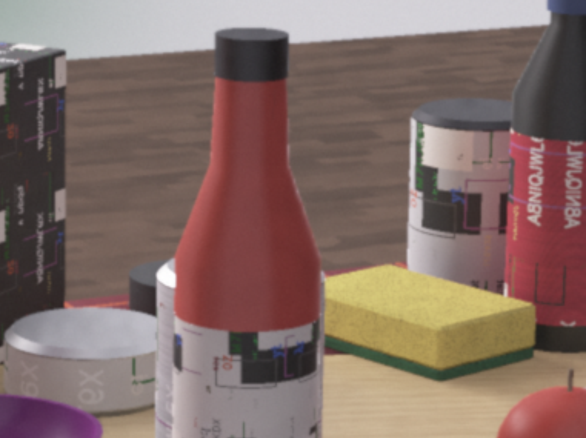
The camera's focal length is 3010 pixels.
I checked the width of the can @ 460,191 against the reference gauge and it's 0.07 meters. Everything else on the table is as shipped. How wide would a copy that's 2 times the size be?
0.14 meters
